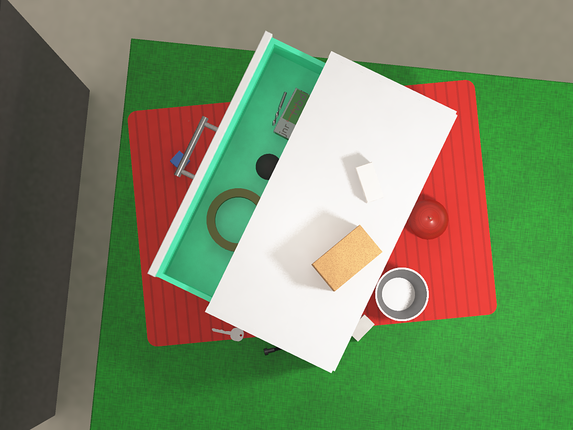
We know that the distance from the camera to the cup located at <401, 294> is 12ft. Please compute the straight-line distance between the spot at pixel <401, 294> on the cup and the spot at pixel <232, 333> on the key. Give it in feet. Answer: 1.3ft
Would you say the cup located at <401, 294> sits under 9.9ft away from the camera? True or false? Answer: False
